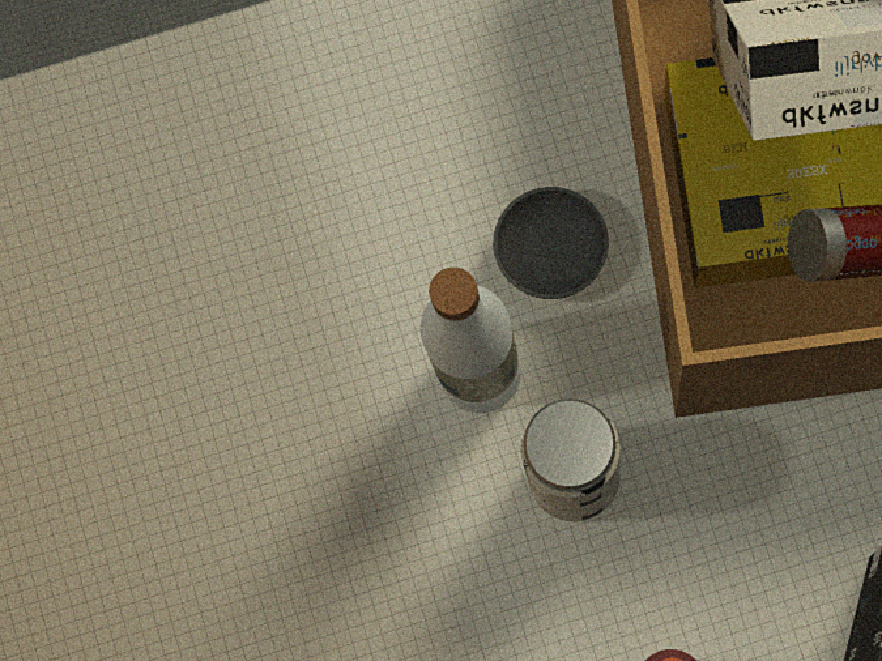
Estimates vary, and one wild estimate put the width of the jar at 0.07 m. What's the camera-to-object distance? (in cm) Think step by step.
Actual size ≈ 6.3 cm
Edges: (523, 459), (620, 459)
Apparent size = 620 - 523 = 97 px
Focal length ≈ 1920 px
Depth = focal length × actual size / apparent size = 1920 × 6.3 / 97 = 124.7 cm
